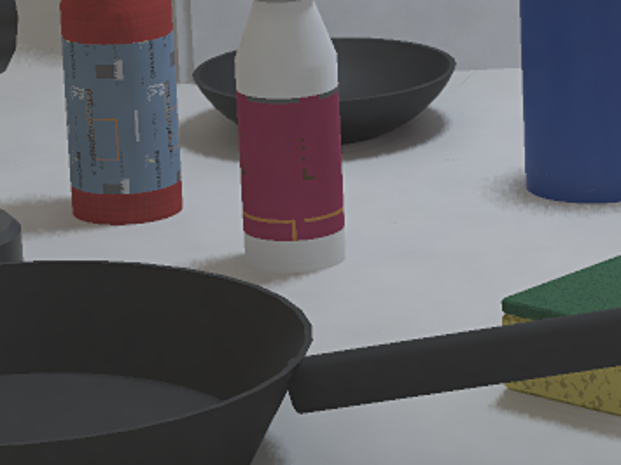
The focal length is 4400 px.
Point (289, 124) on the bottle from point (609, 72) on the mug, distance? 0.17 metres
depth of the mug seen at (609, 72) 2.04 metres
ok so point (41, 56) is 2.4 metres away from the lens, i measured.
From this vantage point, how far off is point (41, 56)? 2.4 metres
